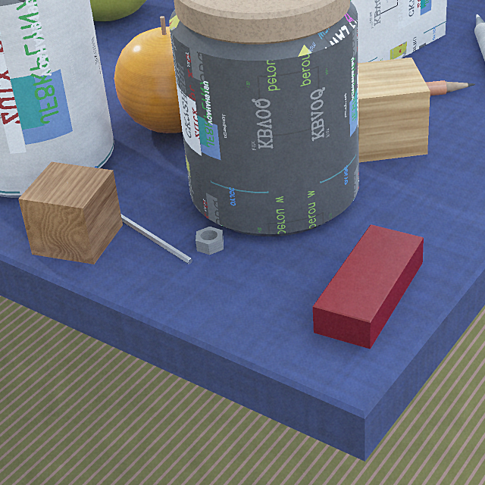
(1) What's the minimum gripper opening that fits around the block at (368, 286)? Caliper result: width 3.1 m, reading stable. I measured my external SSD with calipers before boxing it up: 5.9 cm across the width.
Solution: 3.1 m can't be right. It looks like about 3.1 cm.
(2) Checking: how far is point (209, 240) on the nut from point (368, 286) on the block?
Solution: 9.1 cm
